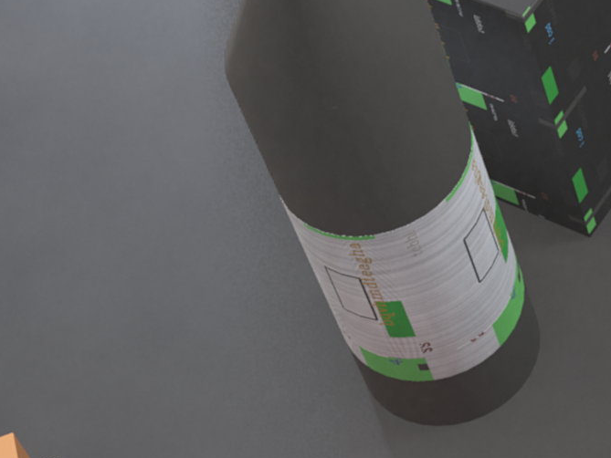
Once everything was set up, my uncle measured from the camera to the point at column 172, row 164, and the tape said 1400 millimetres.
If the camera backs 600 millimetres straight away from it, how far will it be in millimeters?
2000 millimetres
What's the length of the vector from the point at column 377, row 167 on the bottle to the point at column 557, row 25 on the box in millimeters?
150 millimetres
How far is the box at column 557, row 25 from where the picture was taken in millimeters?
1185 millimetres
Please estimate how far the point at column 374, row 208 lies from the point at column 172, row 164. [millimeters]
313 millimetres
